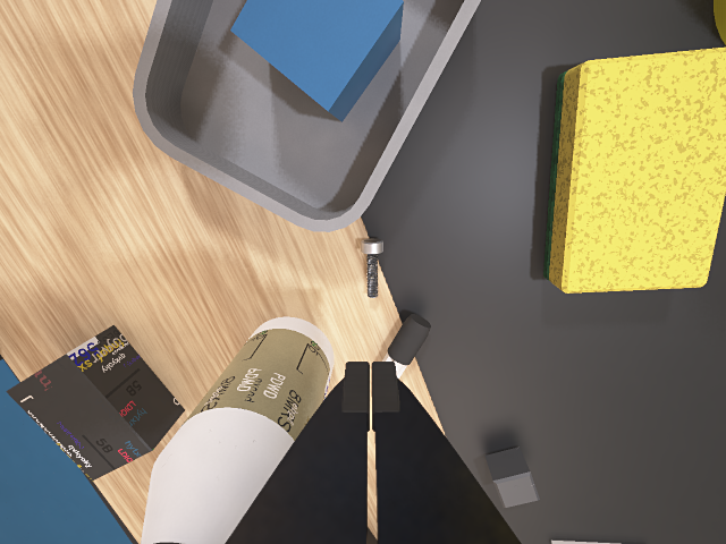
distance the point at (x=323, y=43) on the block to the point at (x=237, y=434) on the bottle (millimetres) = 135
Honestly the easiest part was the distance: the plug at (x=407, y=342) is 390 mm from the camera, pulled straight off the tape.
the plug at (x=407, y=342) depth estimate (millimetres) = 390
